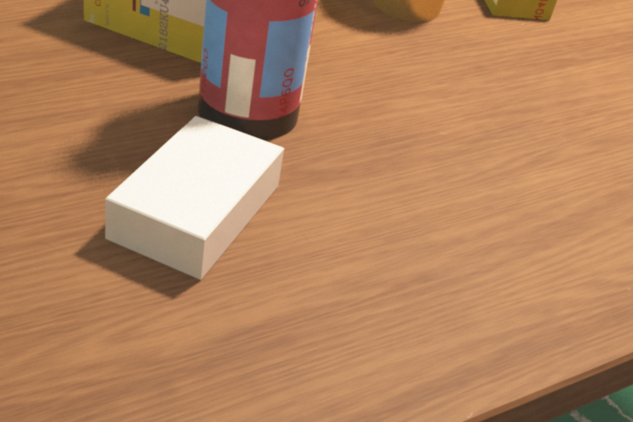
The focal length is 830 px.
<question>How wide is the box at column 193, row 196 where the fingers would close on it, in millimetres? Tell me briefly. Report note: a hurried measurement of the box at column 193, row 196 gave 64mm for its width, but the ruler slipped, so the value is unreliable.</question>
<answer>Looks like 60mm.</answer>
